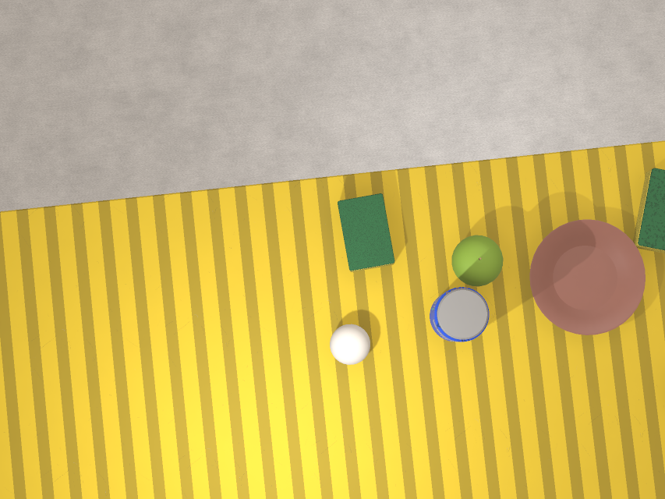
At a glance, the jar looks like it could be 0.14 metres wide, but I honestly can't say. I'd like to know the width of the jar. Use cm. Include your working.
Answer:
Depth ≈ 145.1 cm
Endpoints: (429, 314), (488, 314)
Size in the image = 488 - 429 = 59 px
Focal length ≈ 1120 px
Physical size = depth * size in the image / focal length = 145.1 * 59 / 1120 = 7.6 cm
